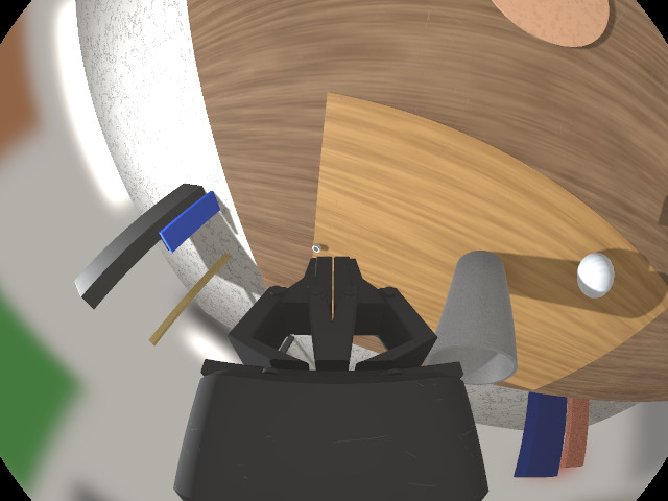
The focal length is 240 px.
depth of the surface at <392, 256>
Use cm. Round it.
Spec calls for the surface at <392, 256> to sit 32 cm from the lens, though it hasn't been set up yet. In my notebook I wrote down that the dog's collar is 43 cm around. 25
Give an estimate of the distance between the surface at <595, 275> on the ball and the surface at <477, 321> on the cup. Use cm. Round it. 12
